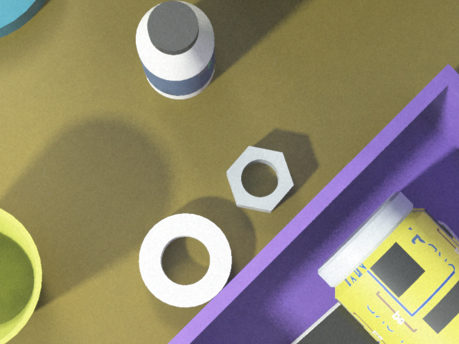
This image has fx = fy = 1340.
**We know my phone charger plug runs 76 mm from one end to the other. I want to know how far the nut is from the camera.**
Approximately 867 mm

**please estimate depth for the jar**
Approximately 792 mm

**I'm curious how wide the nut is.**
Approximately 38 mm

